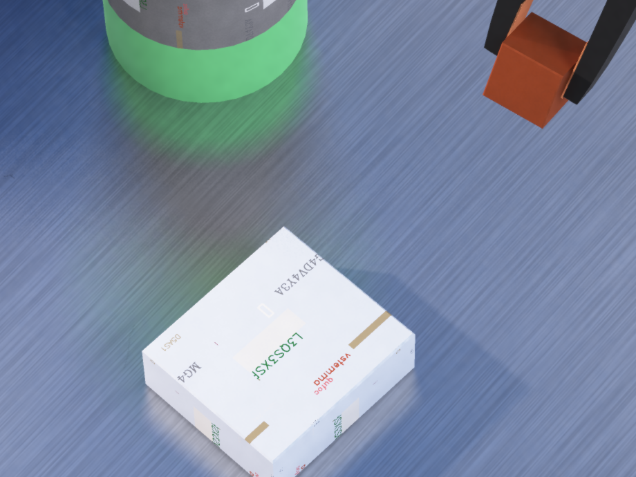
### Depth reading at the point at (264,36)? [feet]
4.8

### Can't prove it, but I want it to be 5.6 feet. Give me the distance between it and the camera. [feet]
4.8

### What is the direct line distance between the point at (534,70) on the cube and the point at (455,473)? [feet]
0.8

